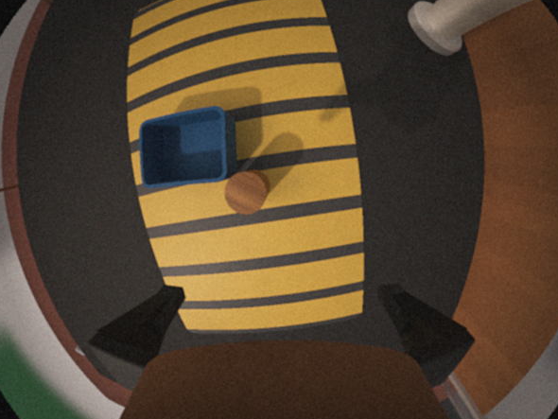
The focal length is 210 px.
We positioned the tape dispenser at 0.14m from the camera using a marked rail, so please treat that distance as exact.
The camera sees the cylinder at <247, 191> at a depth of 0.162m.
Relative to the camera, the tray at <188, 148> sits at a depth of 0.204m.
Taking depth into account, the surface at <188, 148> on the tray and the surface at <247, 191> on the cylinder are 0.099m apart.
